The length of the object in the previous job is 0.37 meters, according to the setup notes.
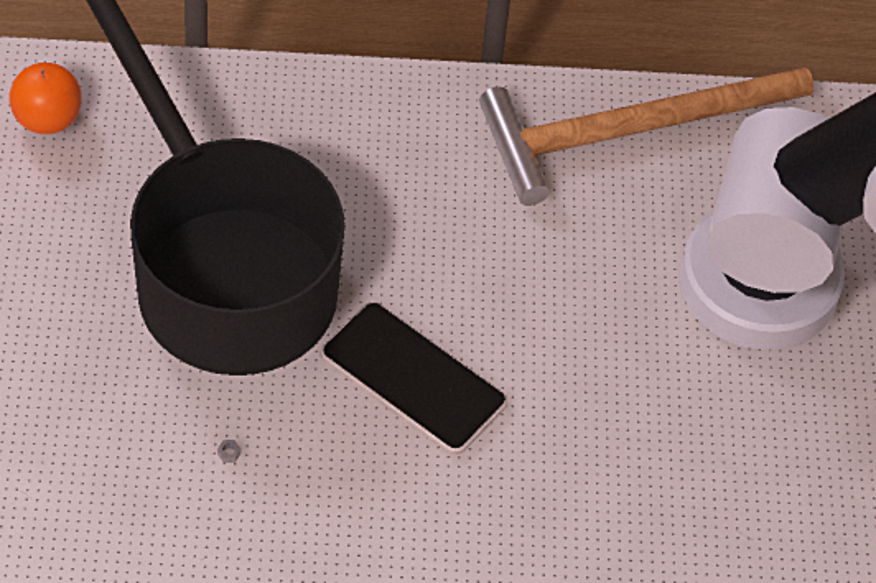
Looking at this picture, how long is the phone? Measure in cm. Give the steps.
Depth ~ 206.7 cm
Edge pixels: (343, 325), (485, 429)
Apparent size = sqrt((485 - 343)**2 + (429 - 325)**2) = 176 px
Focal length ~ 2580 px
Real size = depth * apparent size / focal length = 206.7 * 176 / 2580 = 14.1 cm
